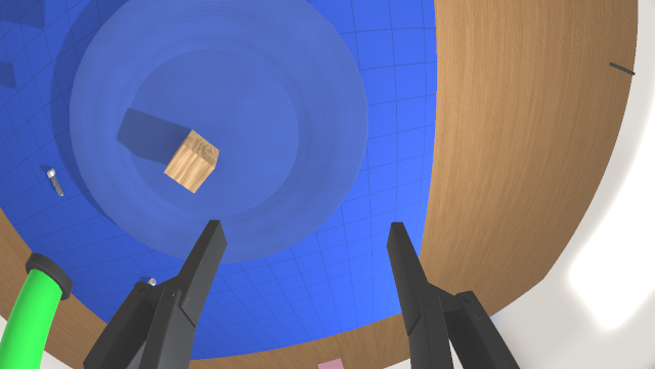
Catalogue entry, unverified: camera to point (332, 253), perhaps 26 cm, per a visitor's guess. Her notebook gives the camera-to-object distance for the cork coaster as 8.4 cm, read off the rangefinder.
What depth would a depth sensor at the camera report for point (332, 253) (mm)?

about 301 mm

